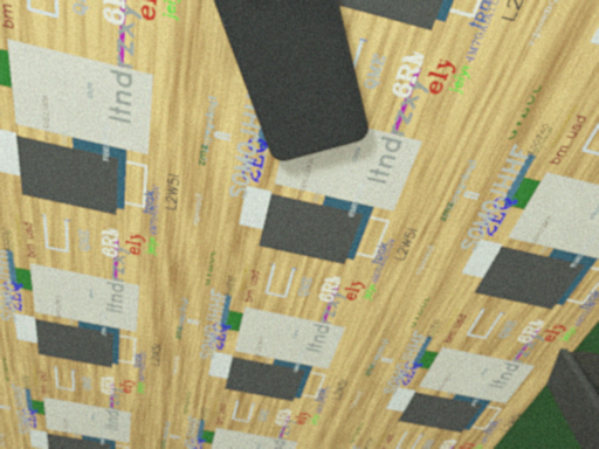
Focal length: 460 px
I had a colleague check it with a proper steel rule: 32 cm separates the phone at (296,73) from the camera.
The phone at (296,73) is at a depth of 32 cm.
